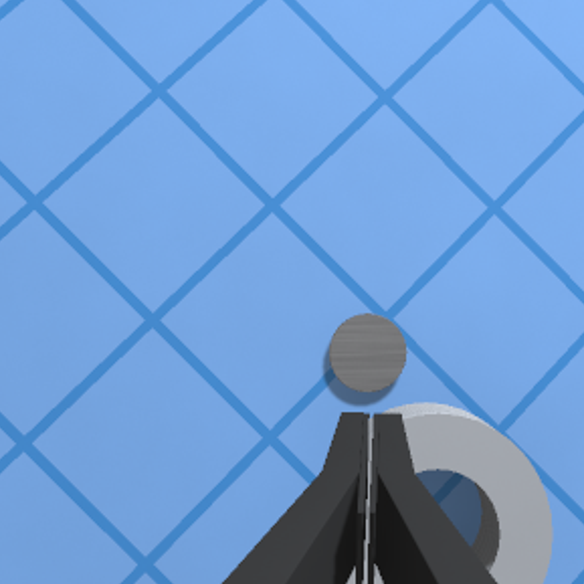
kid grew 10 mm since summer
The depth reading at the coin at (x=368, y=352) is 200 mm.
